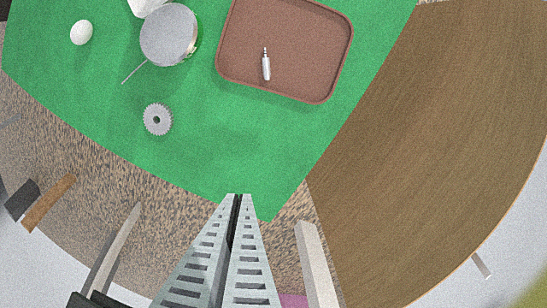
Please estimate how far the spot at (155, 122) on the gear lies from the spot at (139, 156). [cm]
8.6 cm

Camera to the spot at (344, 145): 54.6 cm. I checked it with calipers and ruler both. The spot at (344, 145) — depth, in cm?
54.6 cm

